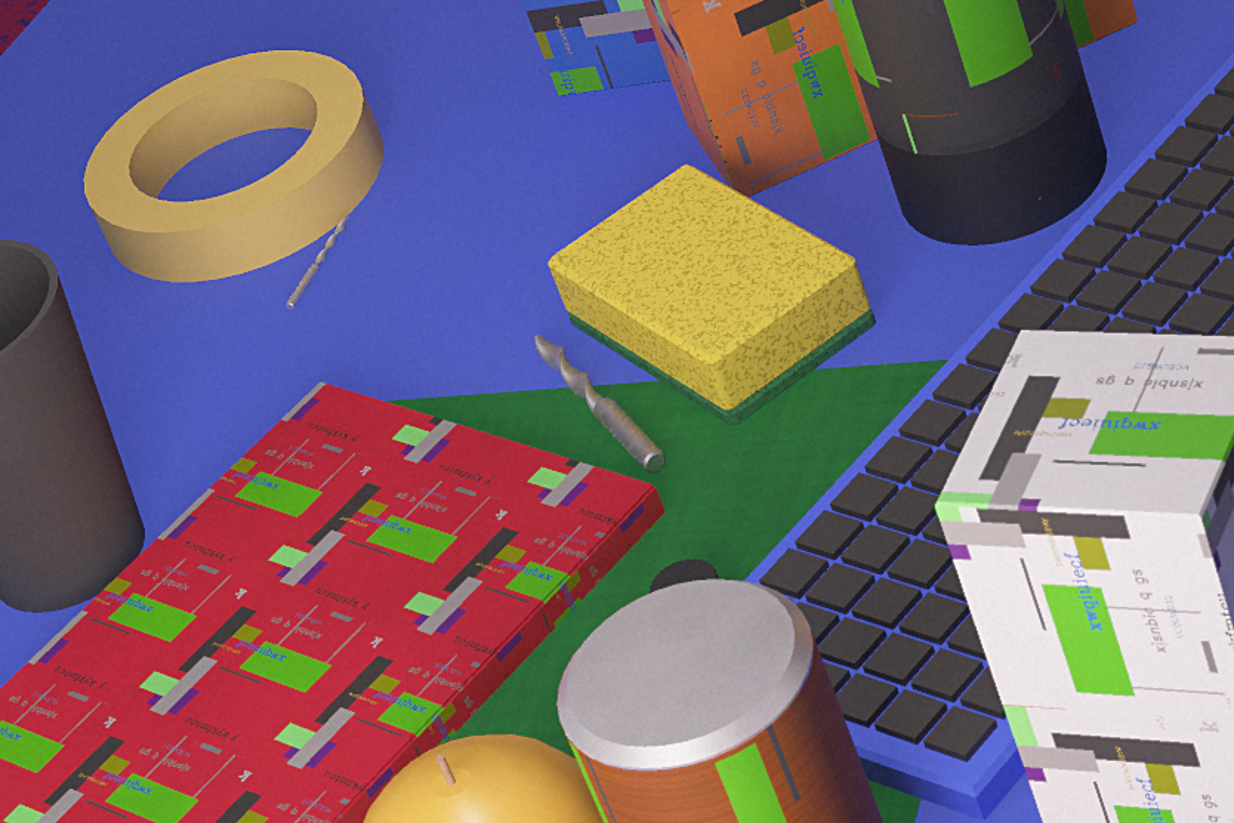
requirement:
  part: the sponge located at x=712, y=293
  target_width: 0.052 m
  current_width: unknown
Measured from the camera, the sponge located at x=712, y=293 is 1.435 m away.
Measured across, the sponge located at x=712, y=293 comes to 0.072 m.
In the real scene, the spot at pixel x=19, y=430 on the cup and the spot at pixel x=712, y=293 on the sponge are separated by 0.236 m, point to point.
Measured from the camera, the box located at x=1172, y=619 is 1.063 m away.
